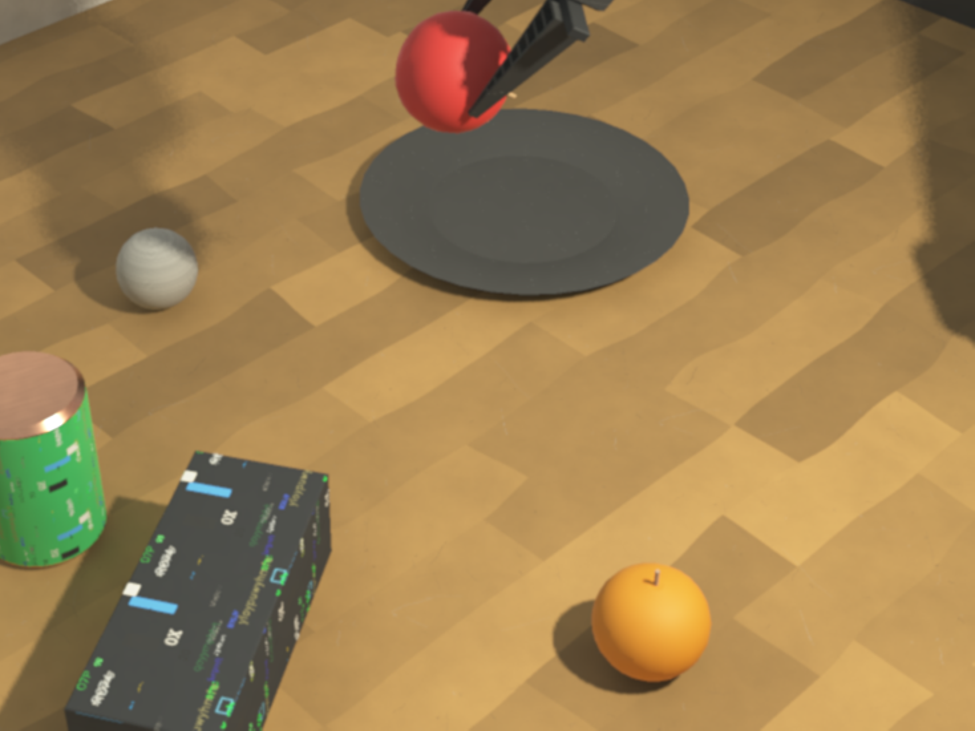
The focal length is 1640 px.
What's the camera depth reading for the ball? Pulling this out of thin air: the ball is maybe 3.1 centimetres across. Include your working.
Real size ≈ 5.4 cm
Opposite edges: (128, 240), (185, 296)
Size in pixels = √((185 − 128)² + (296 − 240)²) = 80 px
Distance = focal length × real size / size in pixels = 1640 × 5.4 / 80 = 110.7 cm
